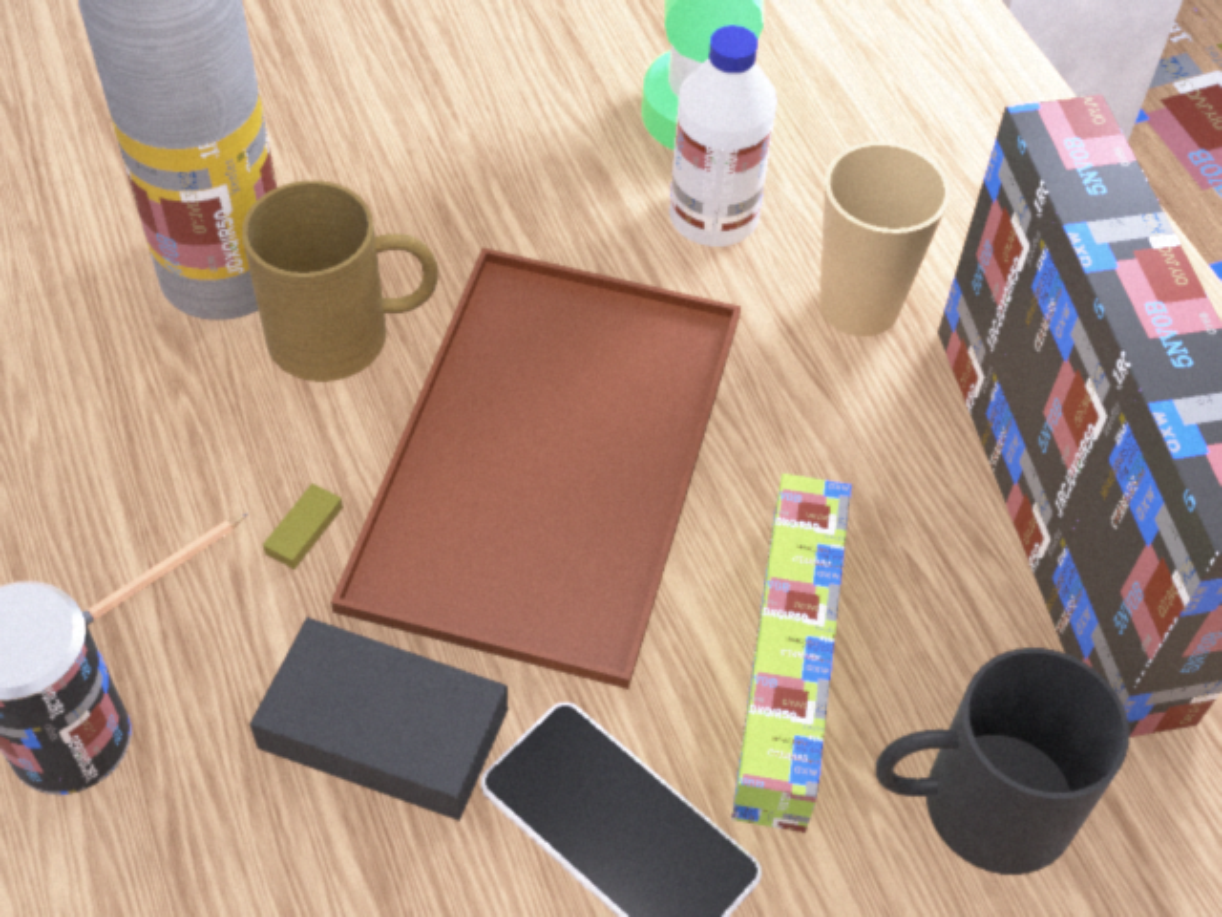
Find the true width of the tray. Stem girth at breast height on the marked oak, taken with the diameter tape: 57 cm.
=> 17.9 cm.
